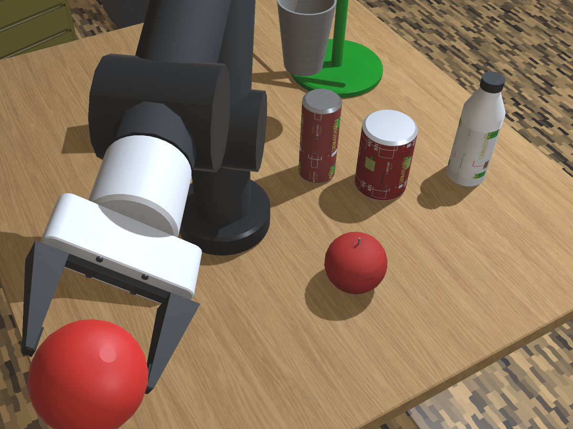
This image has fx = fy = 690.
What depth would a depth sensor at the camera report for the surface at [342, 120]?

~109.1 centimetres

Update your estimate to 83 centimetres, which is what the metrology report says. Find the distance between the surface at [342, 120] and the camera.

83 centimetres

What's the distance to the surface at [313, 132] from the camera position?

~69.9 centimetres

